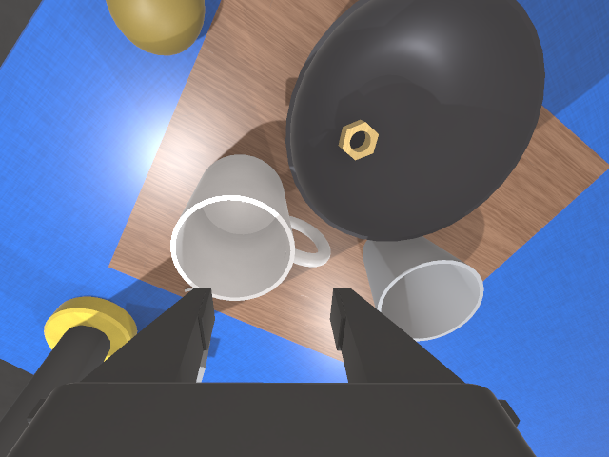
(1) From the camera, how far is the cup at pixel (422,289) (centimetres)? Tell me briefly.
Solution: The range from the camera to the cup at pixel (422,289) is 30.1 cm.
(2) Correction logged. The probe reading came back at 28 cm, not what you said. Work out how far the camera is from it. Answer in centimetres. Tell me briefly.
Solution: The depth of the cup at pixel (422,289) is 28 cm.
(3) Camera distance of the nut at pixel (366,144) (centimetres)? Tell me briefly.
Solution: The nut at pixel (366,144) sits 23.3 cm from the camera.
